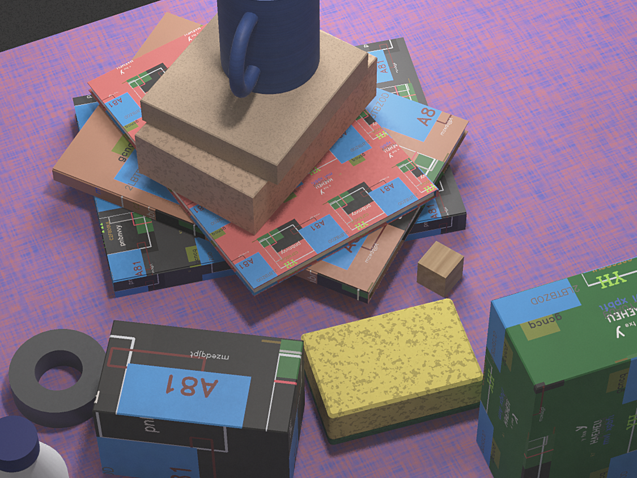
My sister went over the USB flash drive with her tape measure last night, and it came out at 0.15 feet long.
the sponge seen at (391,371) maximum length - 0.4 feet
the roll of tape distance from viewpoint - 4.5 feet
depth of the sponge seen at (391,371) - 4.3 feet
